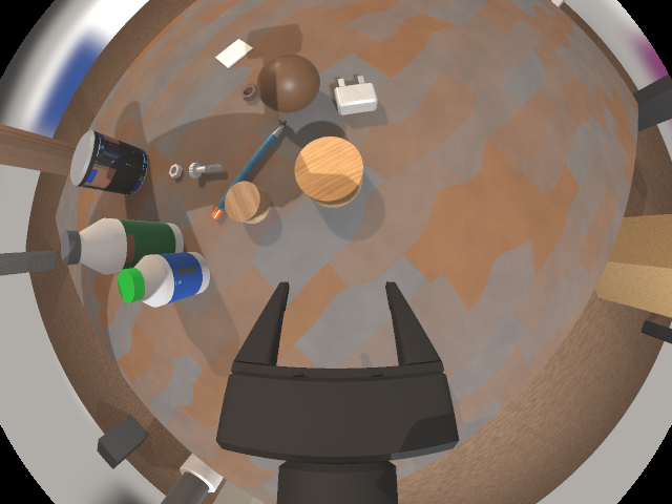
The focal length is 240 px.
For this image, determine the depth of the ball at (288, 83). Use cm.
17.2
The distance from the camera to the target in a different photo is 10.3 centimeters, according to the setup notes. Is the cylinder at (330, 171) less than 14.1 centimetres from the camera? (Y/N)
N
